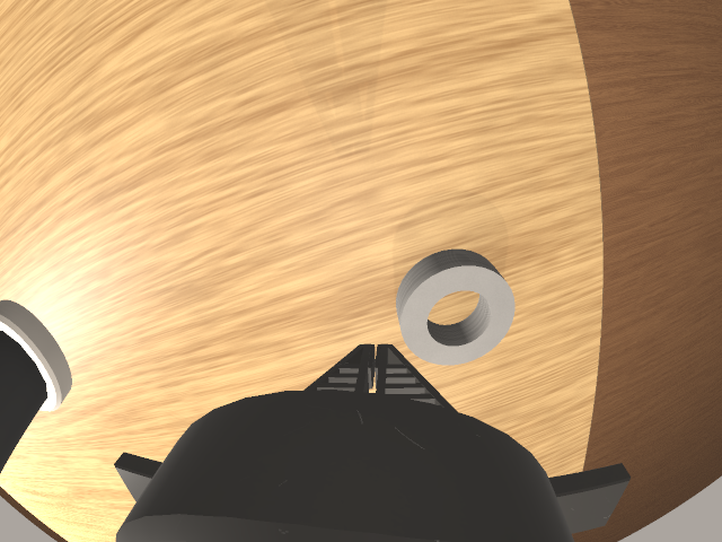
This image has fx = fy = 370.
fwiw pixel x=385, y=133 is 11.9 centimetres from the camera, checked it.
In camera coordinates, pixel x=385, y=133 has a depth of 11.9 centimetres.
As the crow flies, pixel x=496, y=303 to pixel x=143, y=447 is 22.7 centimetres.
